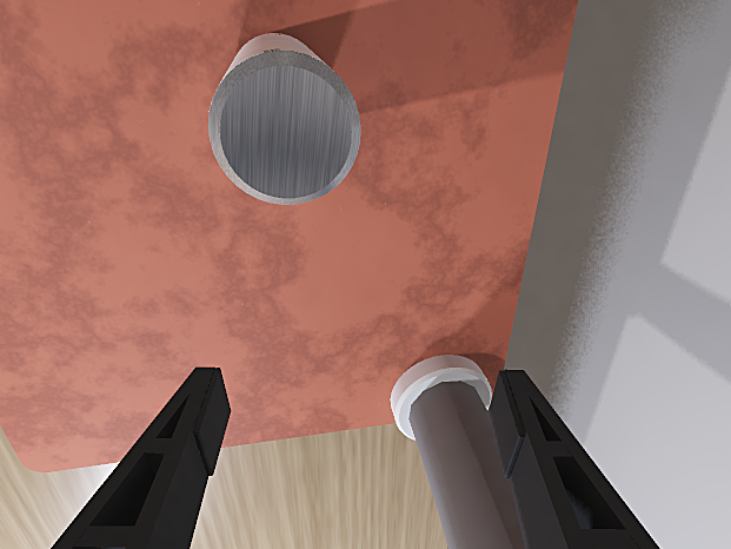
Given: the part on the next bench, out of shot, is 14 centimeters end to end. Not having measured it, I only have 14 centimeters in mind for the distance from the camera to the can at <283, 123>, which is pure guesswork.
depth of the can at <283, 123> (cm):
16
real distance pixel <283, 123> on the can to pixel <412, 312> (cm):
24
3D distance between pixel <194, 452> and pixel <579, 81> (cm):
88
